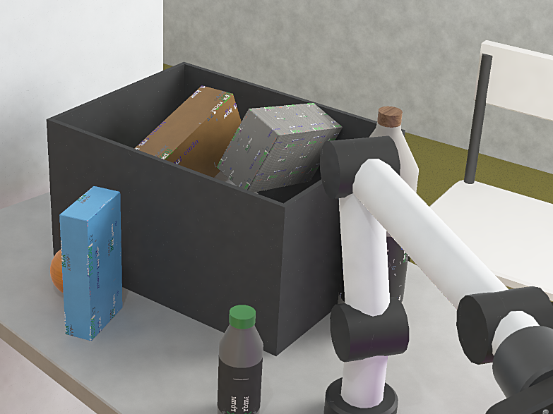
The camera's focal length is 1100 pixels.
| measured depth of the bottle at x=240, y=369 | 4 ft |
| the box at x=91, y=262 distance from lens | 5 ft |
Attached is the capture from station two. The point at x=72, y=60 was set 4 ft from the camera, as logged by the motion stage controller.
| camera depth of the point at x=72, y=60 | 4 ft |
